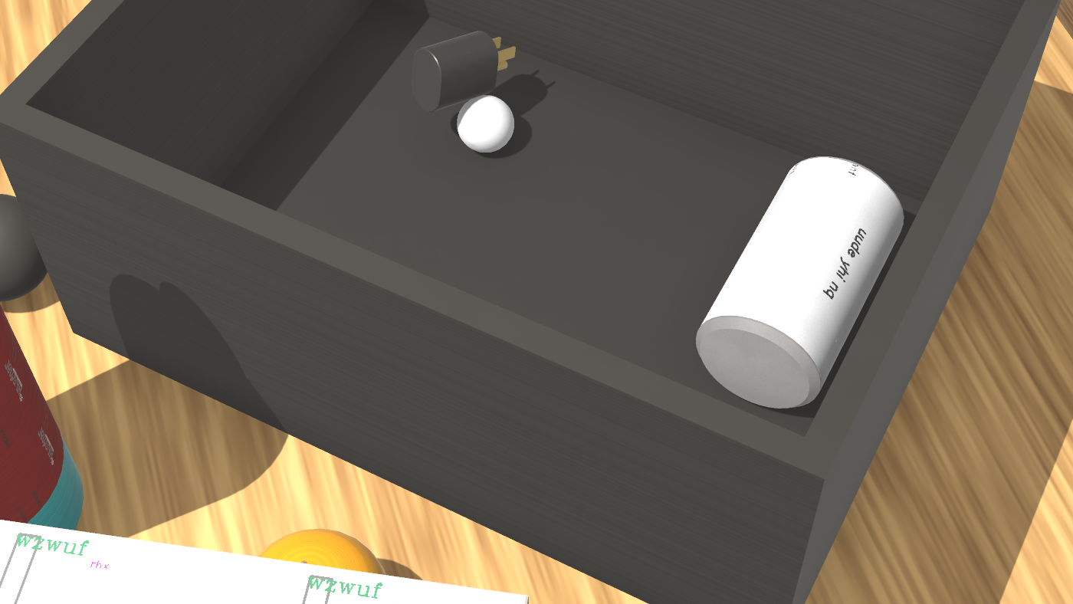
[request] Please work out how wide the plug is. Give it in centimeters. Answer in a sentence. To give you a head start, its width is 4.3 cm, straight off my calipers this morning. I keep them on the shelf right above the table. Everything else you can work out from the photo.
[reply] For the plug, the width is 4.3 cm.
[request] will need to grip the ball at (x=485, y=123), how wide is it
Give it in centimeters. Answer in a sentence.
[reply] The ball at (x=485, y=123) measures 3.9 cm across.
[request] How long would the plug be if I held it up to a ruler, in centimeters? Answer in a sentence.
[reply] The longest visible dimension of the plug is 7.8 cm.
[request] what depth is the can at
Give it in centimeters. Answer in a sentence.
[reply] The camera is separated from the can by 99.3 cm.
